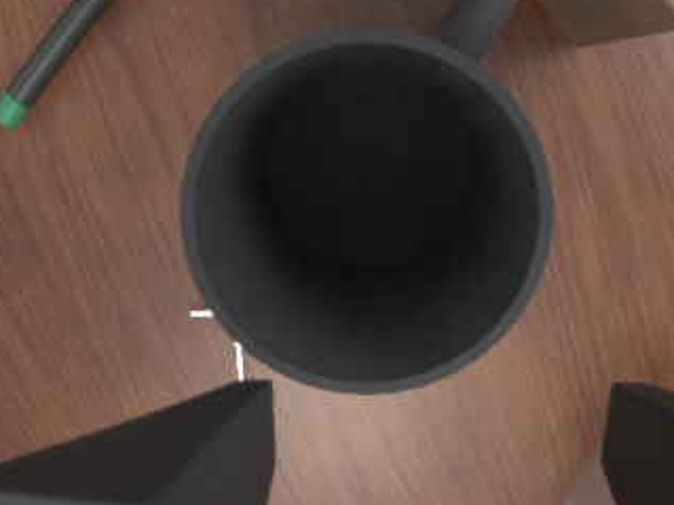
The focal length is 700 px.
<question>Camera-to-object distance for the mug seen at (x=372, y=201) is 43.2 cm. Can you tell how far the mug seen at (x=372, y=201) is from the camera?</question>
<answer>43.2 cm from the camera.</answer>
